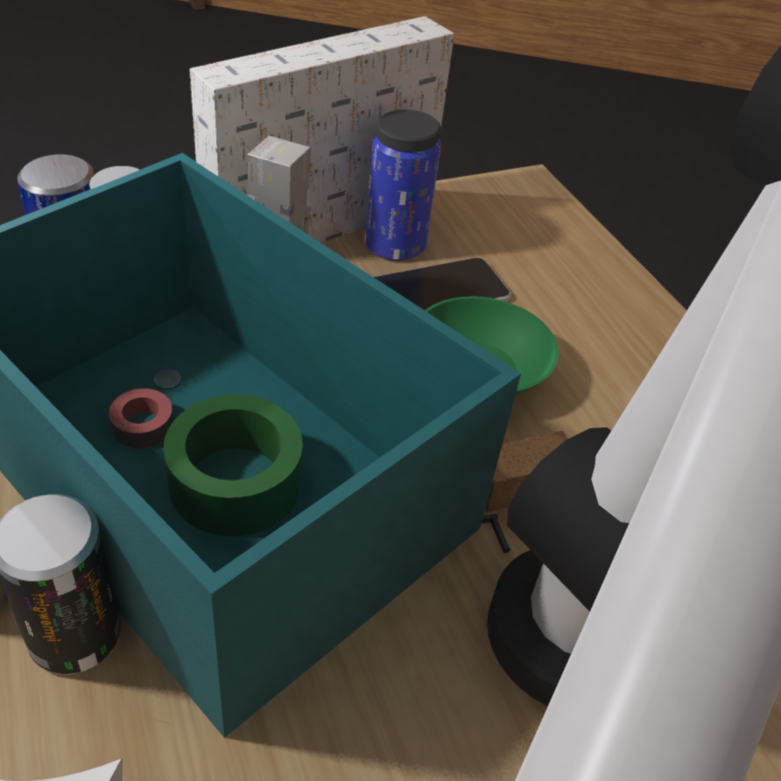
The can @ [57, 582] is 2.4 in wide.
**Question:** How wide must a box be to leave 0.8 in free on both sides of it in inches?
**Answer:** 4 in.

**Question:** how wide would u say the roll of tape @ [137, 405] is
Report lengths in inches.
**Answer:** 2 in.

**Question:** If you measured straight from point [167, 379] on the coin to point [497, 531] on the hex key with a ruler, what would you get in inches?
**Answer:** 12.6 in.

